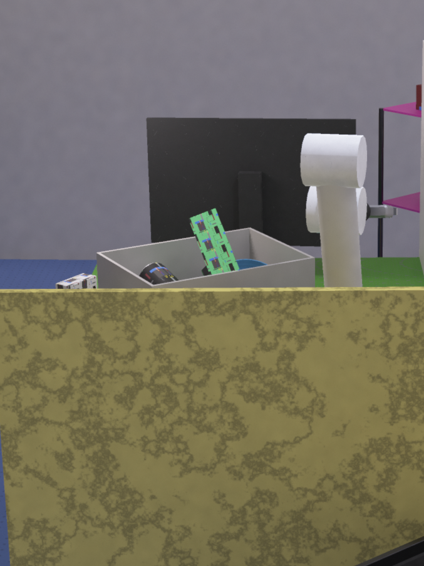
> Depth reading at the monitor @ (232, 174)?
3.67 m.
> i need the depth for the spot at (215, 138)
3.65 m.
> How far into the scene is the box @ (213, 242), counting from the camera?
3.29 m.
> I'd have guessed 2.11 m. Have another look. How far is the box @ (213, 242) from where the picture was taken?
3.29 m.
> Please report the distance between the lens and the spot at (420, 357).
2.65 m.
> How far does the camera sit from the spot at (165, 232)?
3.75 m.
